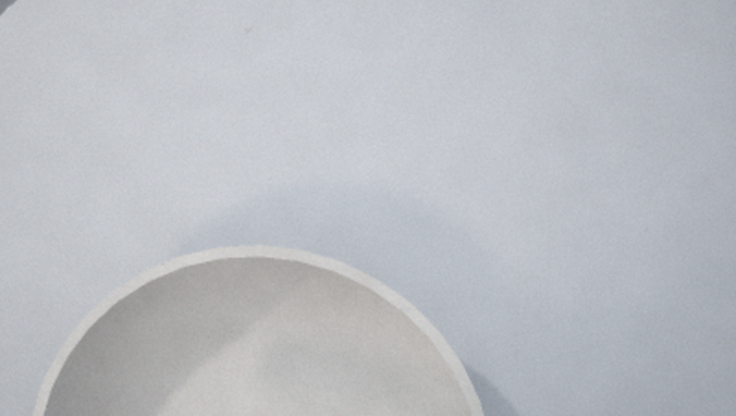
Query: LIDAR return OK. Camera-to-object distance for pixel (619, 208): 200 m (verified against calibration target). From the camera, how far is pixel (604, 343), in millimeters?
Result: 187 millimeters
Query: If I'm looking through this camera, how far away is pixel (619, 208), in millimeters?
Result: I think there's been a mix-up: it looks like 201 millimeters, not 200 m.
